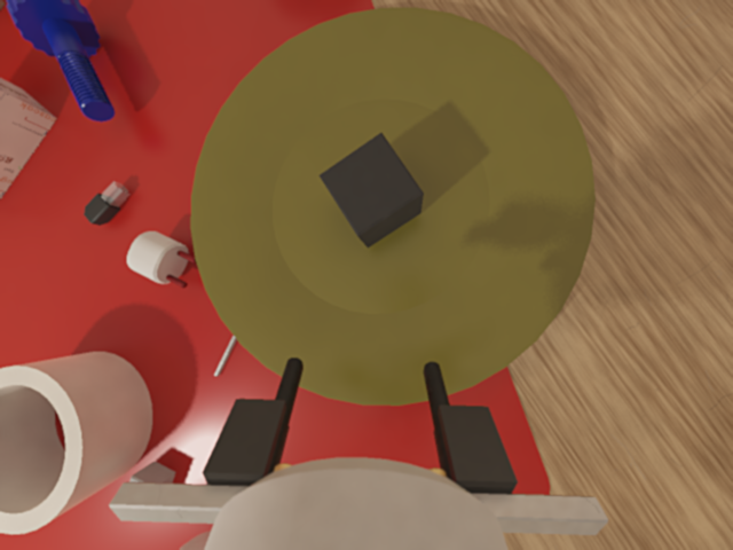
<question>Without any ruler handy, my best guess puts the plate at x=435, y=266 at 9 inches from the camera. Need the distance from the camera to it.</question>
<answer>7.6 inches</answer>
